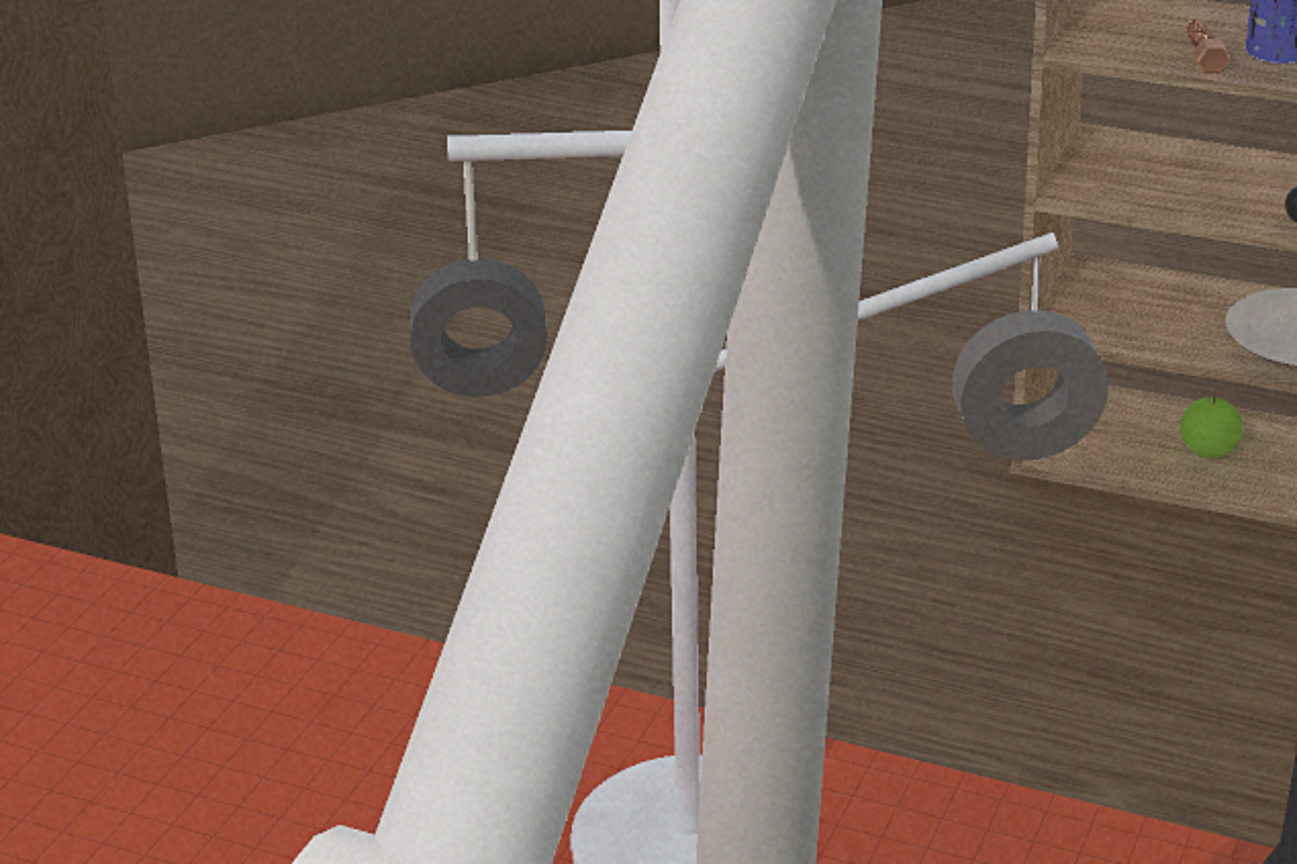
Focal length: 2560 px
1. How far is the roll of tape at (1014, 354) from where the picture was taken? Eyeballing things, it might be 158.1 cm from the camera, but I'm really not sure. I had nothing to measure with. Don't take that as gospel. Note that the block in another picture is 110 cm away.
115.1 cm
